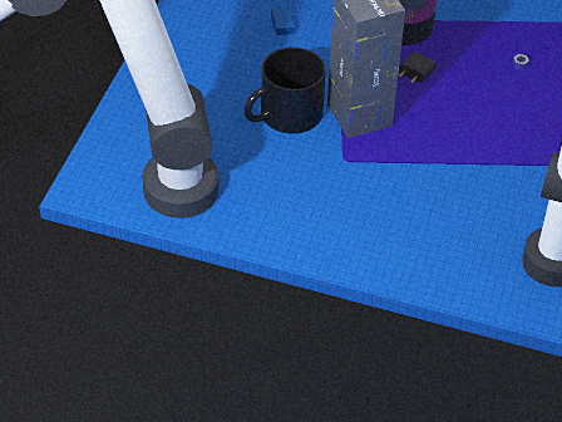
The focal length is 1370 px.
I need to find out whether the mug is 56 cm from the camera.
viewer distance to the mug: 179 cm.
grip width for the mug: 9 cm.
